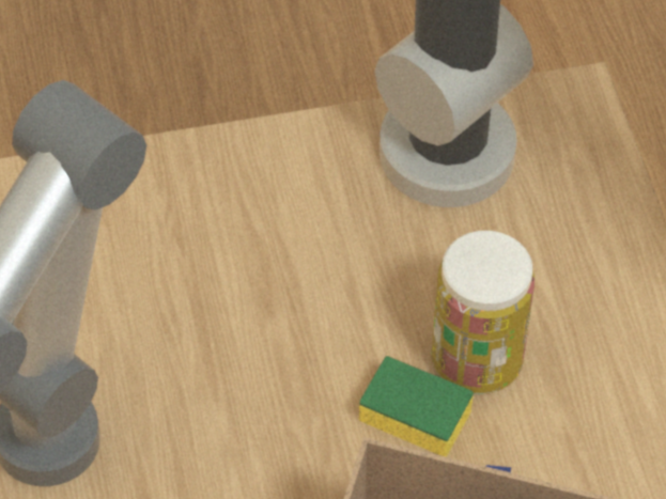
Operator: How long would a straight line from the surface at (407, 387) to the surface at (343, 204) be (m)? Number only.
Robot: 0.25
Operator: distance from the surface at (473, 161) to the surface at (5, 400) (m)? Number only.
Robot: 0.55
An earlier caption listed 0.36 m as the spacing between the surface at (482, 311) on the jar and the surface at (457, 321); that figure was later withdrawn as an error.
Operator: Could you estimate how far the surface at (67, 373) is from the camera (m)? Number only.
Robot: 1.99
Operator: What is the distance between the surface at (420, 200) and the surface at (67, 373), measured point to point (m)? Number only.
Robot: 0.46
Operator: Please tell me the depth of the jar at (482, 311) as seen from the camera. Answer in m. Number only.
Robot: 2.05
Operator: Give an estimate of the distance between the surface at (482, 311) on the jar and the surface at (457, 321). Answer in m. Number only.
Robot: 0.03
